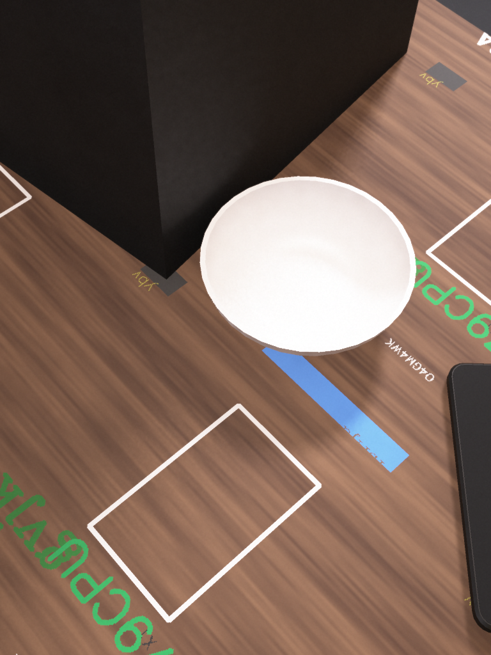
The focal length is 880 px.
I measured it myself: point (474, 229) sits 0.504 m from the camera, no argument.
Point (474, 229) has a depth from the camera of 0.504 m.
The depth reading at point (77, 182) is 0.472 m.
